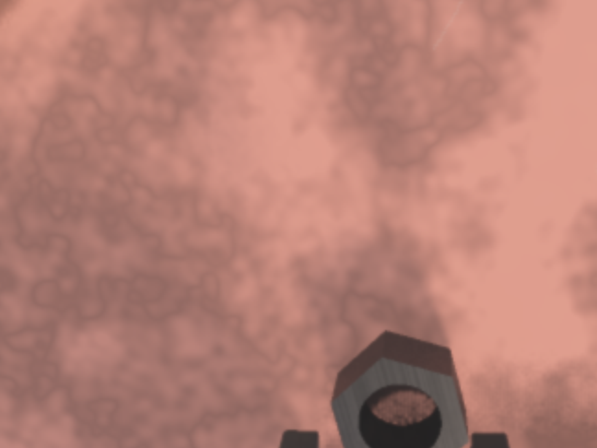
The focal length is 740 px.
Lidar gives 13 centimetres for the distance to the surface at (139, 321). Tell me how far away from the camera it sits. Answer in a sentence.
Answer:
The distance from the camera to the surface at (139, 321) is 13 centimetres.
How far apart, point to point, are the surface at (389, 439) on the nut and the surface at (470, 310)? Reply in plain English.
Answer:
Straight-line distance, the surface at (389, 439) on the nut to the surface at (470, 310): 2.5 centimetres.
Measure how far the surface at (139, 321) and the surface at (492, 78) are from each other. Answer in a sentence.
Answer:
Between the surface at (139, 321) and the surface at (492, 78), the distance is 7.1 centimetres.
